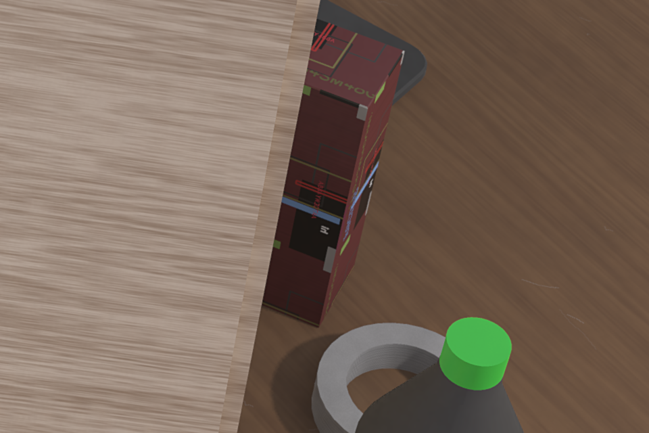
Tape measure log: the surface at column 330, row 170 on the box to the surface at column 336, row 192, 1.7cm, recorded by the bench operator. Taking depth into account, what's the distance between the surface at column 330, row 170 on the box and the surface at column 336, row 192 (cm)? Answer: Between the surface at column 330, row 170 on the box and the surface at column 336, row 192, the distance is 1.7cm.
